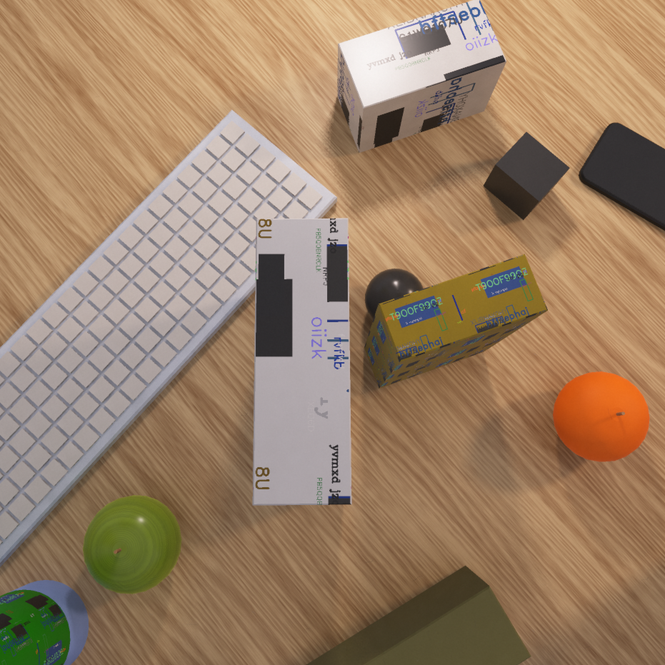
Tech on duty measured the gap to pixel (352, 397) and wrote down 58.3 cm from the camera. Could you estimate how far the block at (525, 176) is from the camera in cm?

That's 57 cm.

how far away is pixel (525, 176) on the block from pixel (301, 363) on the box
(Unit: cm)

Straight line: 29.7 cm.

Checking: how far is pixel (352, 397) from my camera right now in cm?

It's 58.3 cm.

